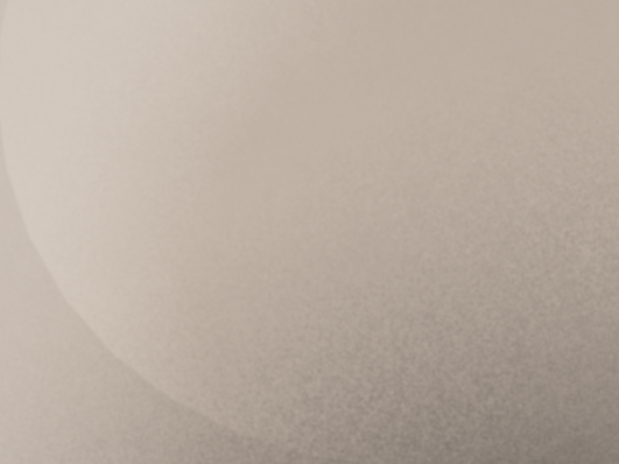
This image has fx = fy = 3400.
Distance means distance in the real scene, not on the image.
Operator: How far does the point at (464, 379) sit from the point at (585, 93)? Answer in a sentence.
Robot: My estimate is 4.3 centimetres.
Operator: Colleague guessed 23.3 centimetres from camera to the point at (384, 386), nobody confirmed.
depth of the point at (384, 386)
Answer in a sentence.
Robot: I'd say 44.4 centimetres.
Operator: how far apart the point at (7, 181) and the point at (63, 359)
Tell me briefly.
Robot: Estimated: 2.9 centimetres.
